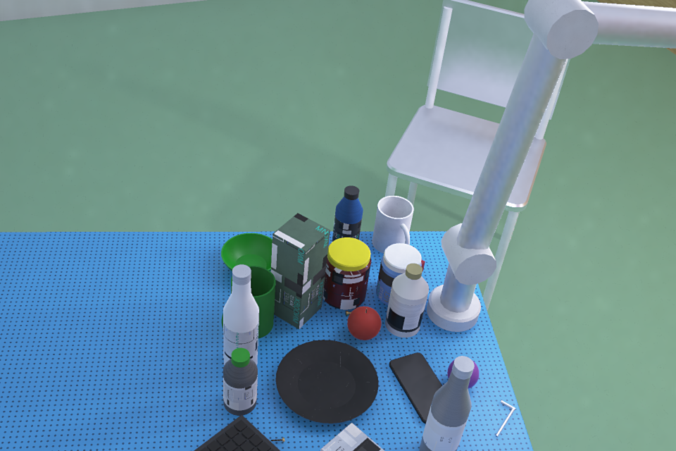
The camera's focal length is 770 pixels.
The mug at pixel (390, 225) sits 1.59 m from the camera.
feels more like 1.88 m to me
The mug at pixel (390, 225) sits 1.59 m from the camera.
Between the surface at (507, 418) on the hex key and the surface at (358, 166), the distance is 1.86 m.
